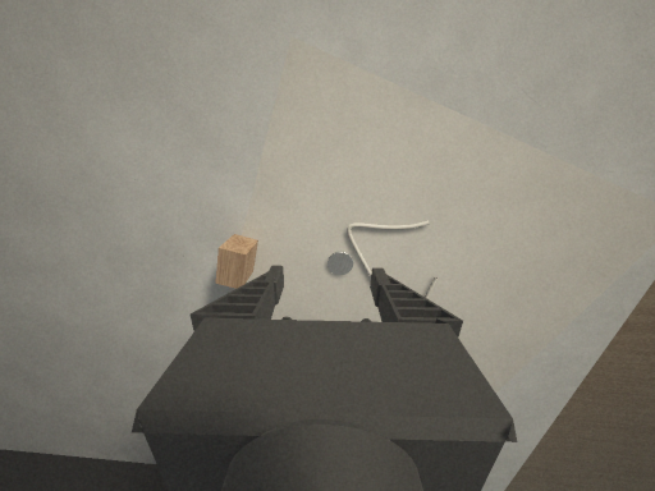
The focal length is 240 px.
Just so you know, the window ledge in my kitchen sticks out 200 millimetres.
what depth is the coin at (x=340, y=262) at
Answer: 225 millimetres
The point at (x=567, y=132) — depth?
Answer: 174 millimetres
